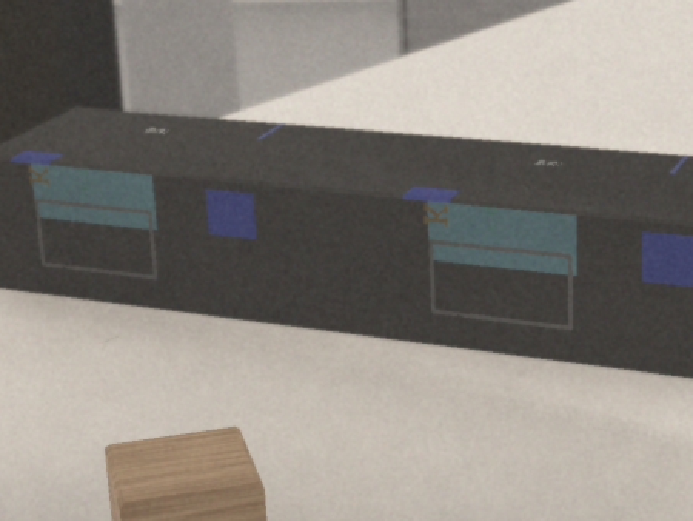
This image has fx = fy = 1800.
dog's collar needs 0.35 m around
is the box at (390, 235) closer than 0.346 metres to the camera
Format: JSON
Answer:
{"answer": false}
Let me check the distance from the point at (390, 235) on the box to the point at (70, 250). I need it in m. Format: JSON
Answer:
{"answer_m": 0.09}
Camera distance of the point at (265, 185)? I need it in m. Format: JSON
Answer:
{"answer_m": 0.427}
